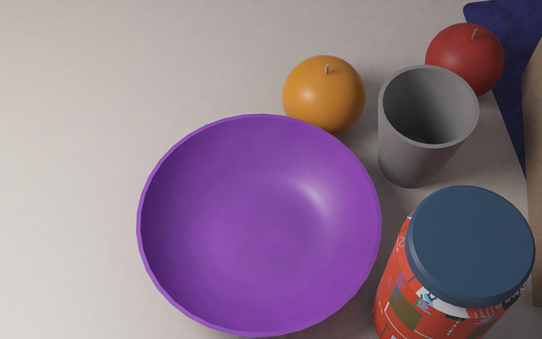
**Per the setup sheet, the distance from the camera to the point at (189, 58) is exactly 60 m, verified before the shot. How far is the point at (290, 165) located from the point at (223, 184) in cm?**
5.3 cm.

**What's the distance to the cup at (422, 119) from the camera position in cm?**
54.4 cm.

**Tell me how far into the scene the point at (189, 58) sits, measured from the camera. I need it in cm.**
60 m can't be right. It looks like about 60.4 cm.

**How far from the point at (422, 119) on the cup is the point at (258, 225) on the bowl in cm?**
15 cm.

